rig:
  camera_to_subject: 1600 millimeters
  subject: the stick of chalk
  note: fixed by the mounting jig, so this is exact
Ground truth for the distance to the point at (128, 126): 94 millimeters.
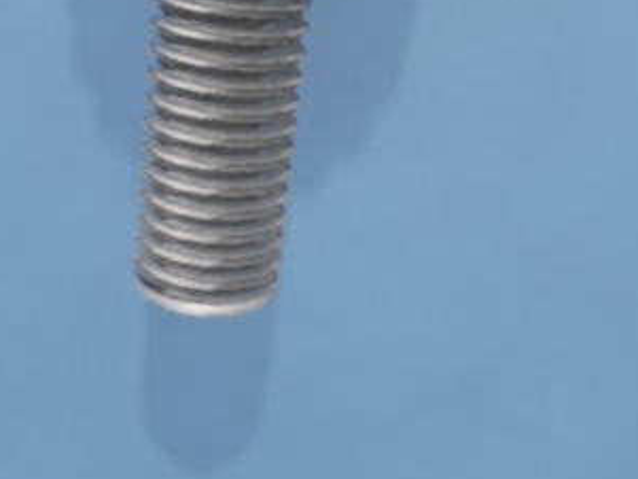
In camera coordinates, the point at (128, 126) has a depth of 94 millimeters.
